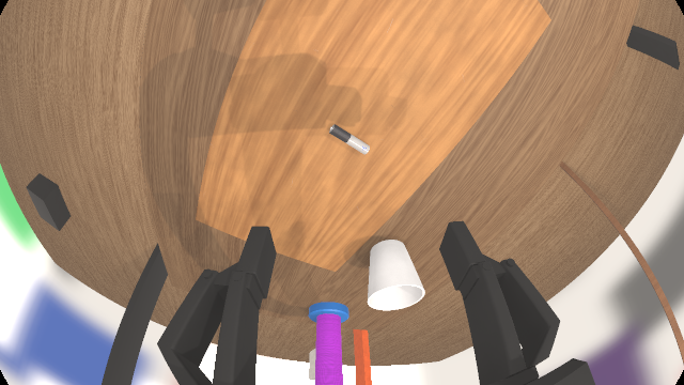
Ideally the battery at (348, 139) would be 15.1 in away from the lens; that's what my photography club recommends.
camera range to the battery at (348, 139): 9.2 in
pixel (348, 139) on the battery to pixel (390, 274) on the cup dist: 6.9 in
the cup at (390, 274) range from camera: 11.4 in
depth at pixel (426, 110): 8.8 in
